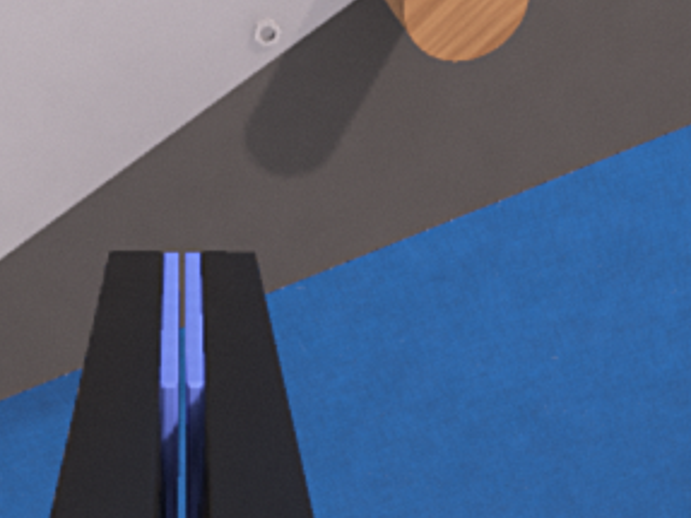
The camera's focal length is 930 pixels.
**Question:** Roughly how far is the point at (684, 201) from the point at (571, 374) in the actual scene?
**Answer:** 0.35 meters.

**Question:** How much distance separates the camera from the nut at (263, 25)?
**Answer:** 0.37 meters.

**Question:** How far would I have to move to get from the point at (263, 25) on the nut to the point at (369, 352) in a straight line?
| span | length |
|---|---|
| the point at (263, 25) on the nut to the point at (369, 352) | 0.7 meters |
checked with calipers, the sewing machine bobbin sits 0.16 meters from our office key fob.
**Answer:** 0.7 meters.

